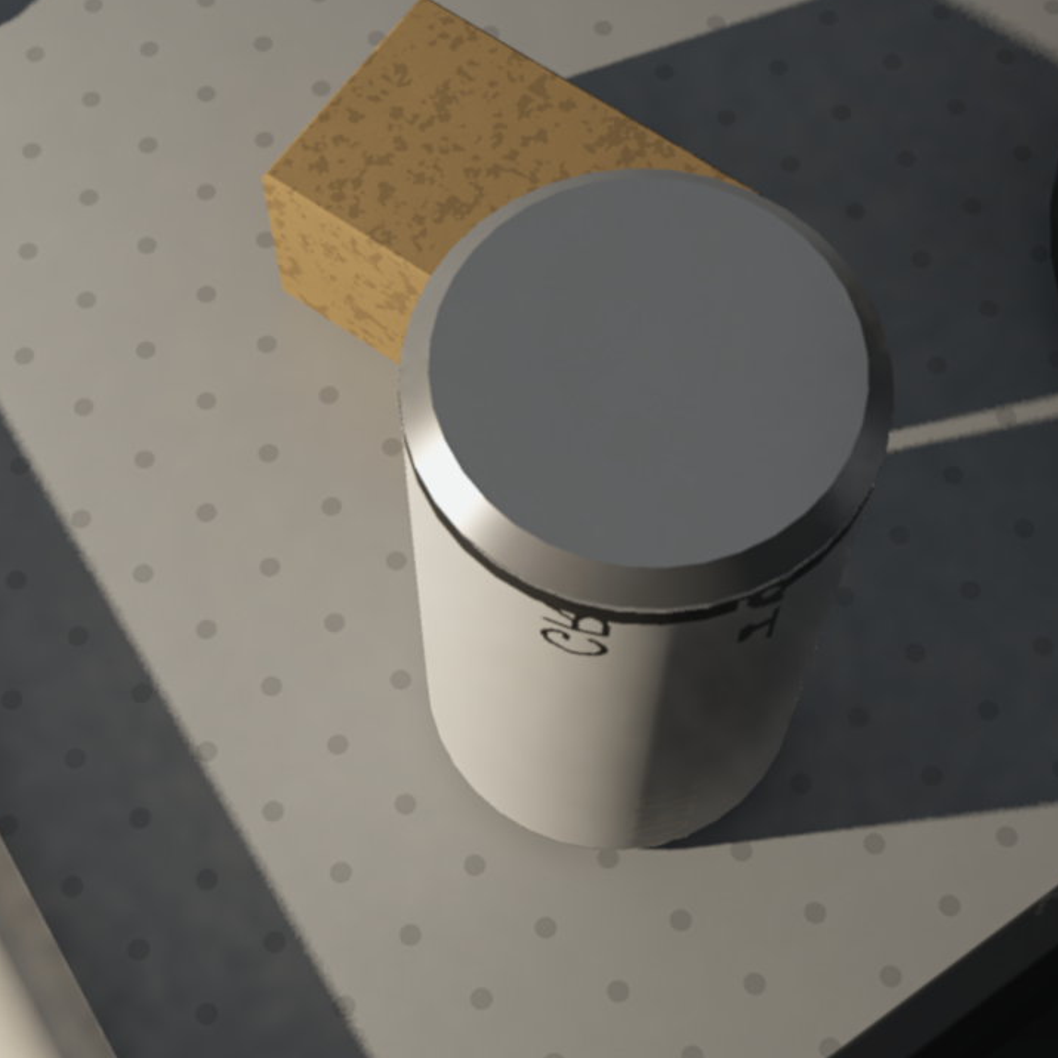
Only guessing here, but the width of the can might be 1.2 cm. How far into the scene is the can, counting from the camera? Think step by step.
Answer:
Actual span ≈ 6.5 cm
Opposite edges: (402, 426), (839, 582)
Span in pixels = √((839 - 402)² + (582 - 426)²) = 464 px
Focal length ≈ 2220 px
Depth = focal length · actual span / span in pixels = 2220 · 6.5 / 464 = 31.1 cm
